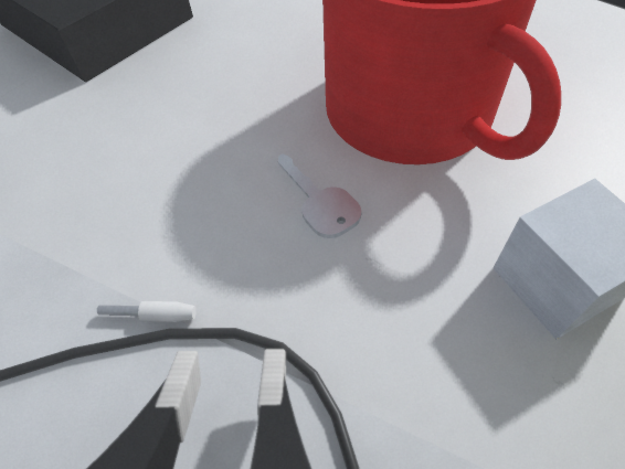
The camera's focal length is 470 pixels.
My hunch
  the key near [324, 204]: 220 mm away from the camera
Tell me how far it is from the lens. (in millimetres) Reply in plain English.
About 215 mm.
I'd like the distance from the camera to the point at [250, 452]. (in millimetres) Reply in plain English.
The point at [250, 452] sits about 160 mm away.
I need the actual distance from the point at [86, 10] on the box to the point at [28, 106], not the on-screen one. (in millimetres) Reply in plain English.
It's about 63 mm.
